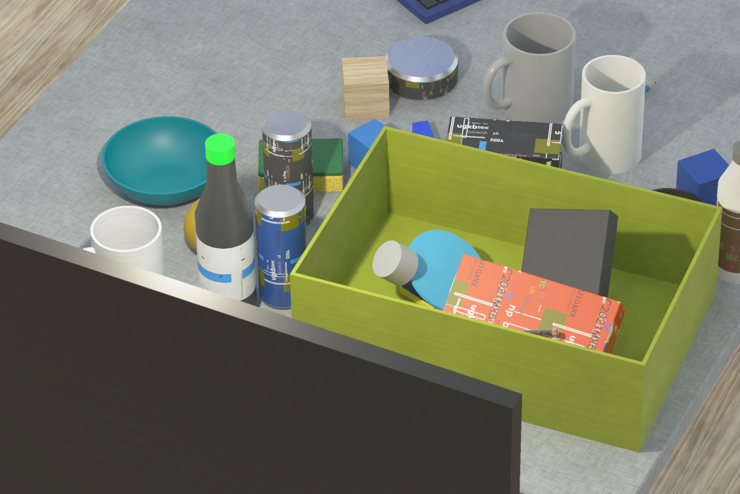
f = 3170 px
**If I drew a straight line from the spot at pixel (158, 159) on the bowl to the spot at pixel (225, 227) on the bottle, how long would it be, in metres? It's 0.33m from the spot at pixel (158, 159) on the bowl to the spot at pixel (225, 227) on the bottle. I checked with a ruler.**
0.33

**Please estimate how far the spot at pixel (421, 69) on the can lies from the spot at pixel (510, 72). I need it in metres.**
0.12

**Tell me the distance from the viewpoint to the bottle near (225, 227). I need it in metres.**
3.31

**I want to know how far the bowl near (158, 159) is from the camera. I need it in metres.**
3.62

